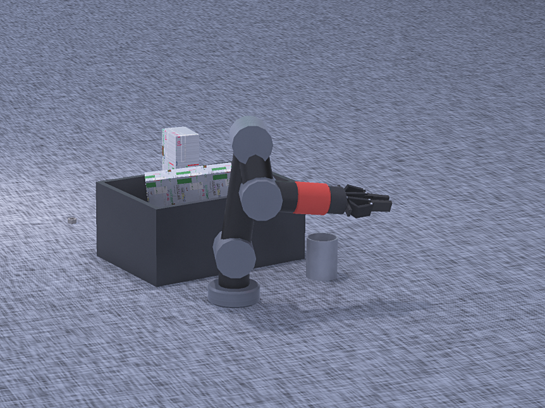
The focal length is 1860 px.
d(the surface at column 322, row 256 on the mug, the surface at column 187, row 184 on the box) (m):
0.3
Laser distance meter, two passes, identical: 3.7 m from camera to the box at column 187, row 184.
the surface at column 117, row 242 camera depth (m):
3.7
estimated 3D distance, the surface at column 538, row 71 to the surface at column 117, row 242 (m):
2.3
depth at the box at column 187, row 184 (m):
3.7
